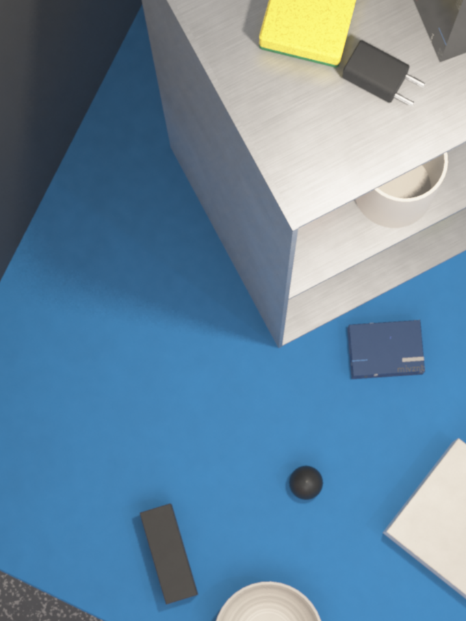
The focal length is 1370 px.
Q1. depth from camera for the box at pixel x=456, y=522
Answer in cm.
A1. ~166.5 centimetres

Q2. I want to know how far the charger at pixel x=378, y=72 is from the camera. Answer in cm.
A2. ~113.7 centimetres

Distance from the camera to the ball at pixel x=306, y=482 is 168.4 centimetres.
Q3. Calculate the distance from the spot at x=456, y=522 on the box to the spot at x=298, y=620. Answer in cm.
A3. ~23 centimetres

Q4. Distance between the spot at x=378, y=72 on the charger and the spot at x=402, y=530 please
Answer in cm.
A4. ~70.8 centimetres

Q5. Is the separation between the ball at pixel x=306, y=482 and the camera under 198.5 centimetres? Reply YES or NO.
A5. YES

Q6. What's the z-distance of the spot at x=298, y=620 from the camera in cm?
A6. ~168.6 centimetres

